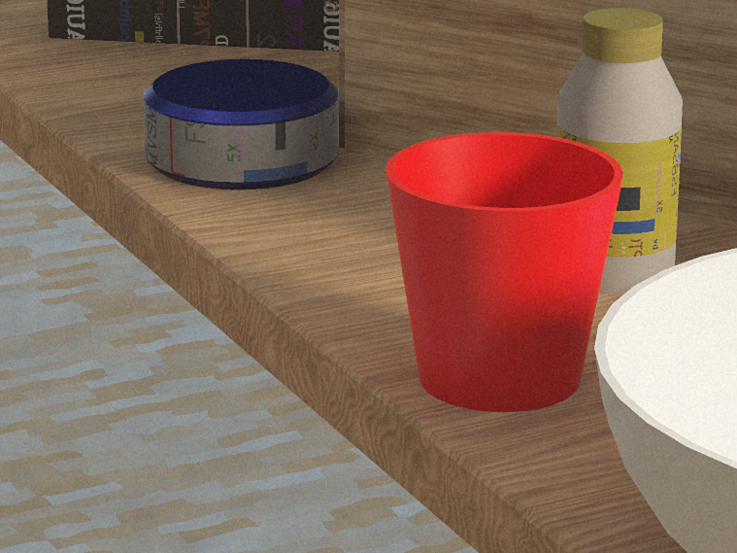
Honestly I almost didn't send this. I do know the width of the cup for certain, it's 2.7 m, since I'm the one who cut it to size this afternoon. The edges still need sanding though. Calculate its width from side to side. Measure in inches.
2.7 m can't be right. It looks like about 2.7 inches.
